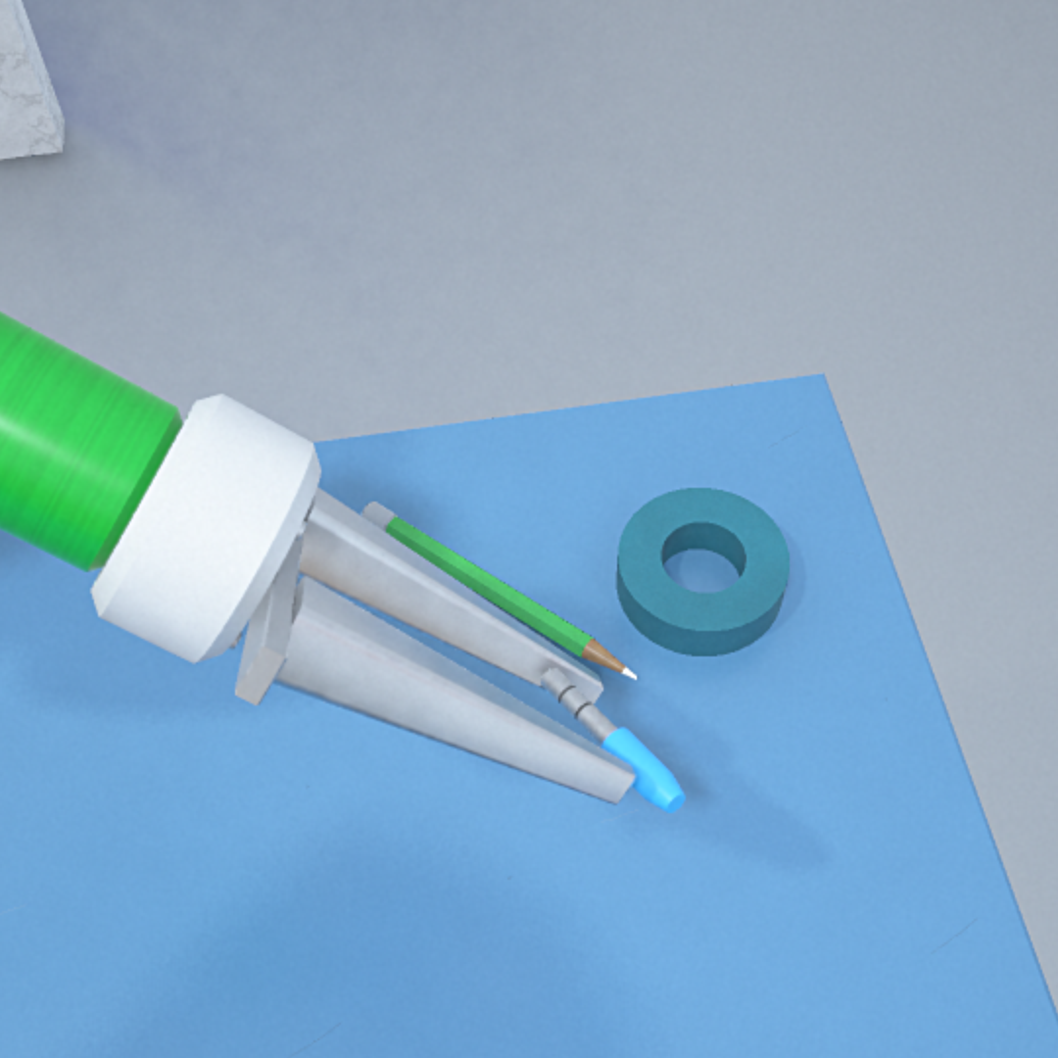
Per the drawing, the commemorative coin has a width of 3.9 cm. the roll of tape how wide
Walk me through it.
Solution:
Distance ≈ 53.0 cm
Edge pixels: (618, 572), (788, 572)
Size in the image = 788 - 618 = 170 px
Focal length ≈ 1420 px
Real size = distance * size in the image / focal length = 53.0 * 170 / 1420 = 6.3 cm
